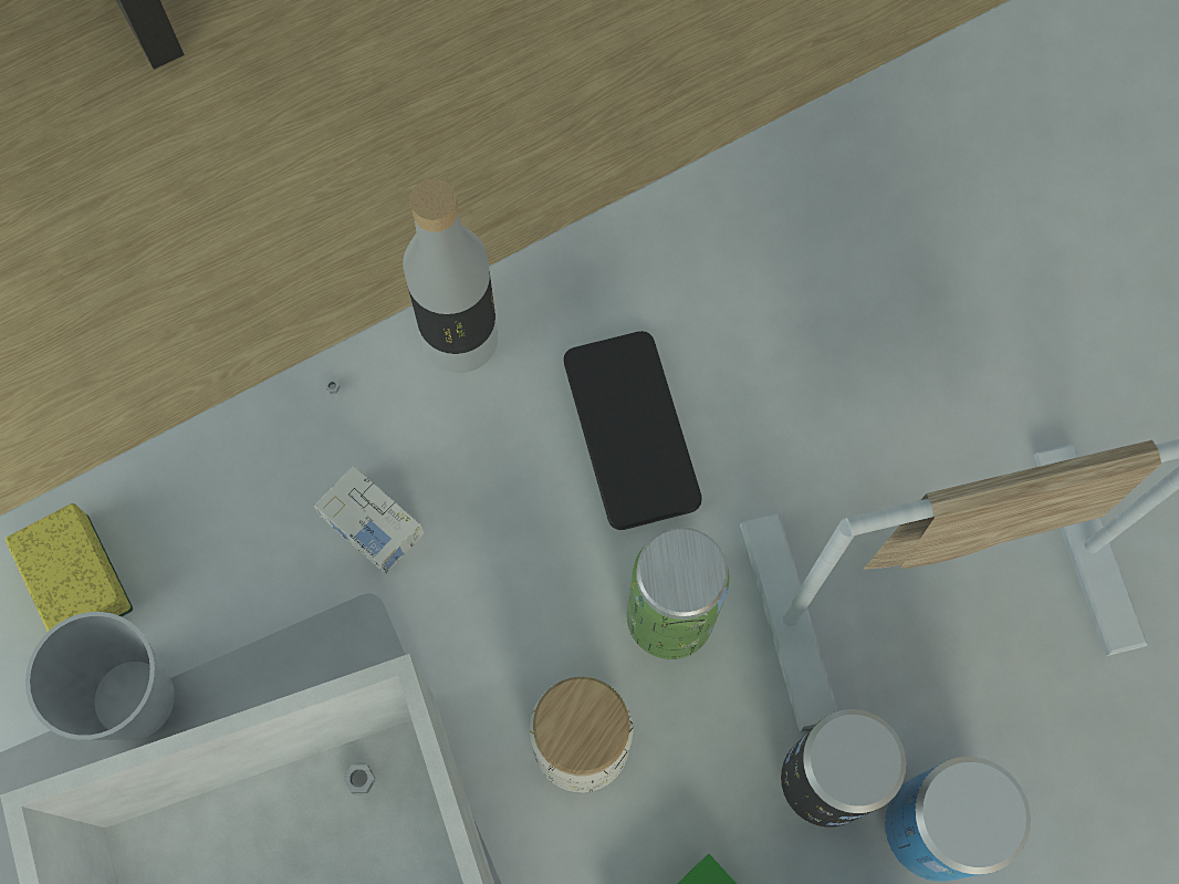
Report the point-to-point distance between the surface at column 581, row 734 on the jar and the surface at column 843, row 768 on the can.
17.1 centimeters
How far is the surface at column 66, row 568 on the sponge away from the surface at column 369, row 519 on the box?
22.2 centimeters
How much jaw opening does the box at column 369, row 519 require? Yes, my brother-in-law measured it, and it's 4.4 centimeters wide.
4.4 centimeters
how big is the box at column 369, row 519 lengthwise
7.3 centimeters
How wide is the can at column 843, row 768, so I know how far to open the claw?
6.5 centimeters
